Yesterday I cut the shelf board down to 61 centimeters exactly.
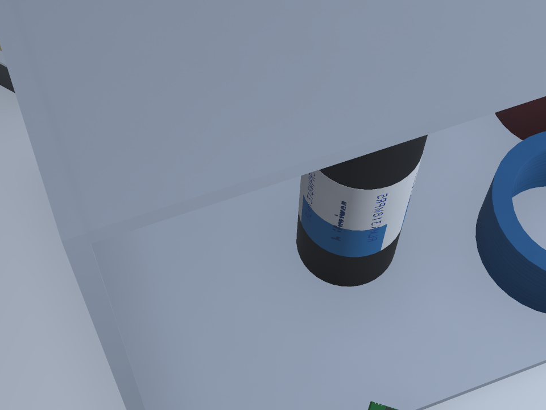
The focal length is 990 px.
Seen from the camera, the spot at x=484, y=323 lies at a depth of 57 centimeters.
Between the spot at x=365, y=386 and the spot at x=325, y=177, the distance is 13 centimeters.
